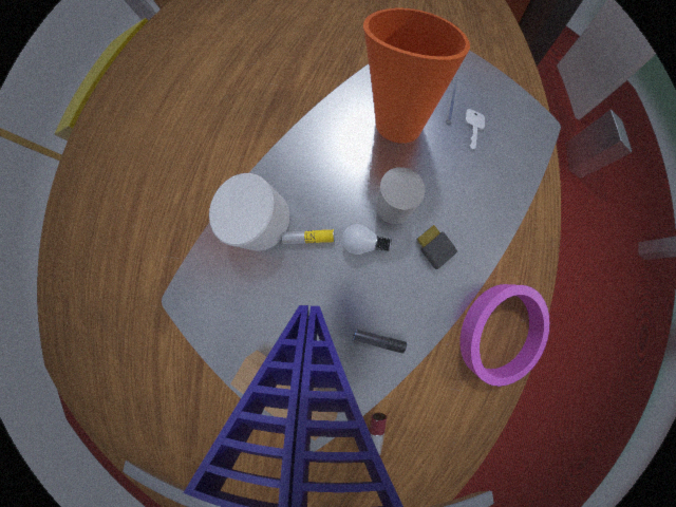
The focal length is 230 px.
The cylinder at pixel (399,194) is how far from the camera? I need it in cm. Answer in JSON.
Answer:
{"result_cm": 14.9}
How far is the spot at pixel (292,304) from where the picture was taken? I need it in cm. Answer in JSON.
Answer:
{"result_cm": 19.7}
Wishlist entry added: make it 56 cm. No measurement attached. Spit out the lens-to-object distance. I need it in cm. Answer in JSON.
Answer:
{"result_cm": 19.7}
